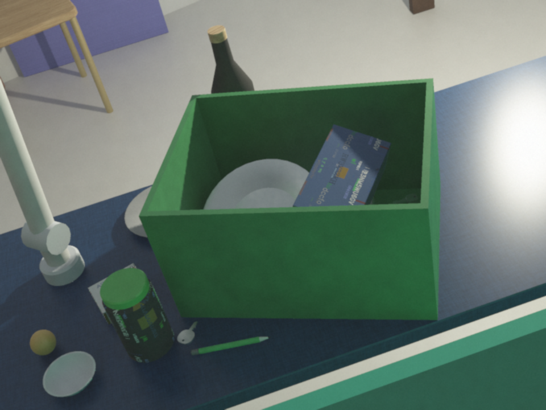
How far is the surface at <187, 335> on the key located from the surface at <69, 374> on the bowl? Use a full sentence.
Going straight from the surface at <187, 335> on the key to the surface at <69, 374> on the bowl covers 18.8 cm.
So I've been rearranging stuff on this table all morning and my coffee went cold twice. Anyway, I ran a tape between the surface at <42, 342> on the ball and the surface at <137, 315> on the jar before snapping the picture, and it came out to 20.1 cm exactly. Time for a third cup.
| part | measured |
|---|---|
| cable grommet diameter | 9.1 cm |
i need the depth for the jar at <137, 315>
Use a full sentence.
The camera sees the jar at <137, 315> at a depth of 107.7 cm.
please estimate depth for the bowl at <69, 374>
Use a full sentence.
The bowl at <69, 374> is at a depth of 115.7 cm.
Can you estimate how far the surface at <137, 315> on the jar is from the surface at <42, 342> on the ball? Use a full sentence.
The distance from the surface at <42, 342> on the ball to the surface at <137, 315> on the jar is 20.1 cm.
